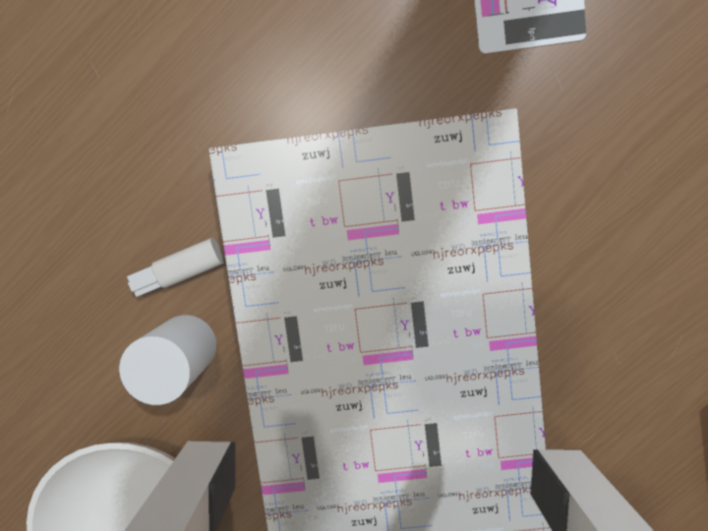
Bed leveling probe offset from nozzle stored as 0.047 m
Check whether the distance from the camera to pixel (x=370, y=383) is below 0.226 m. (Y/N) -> N
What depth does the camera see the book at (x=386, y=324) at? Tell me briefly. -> Maybe 0.266 m.
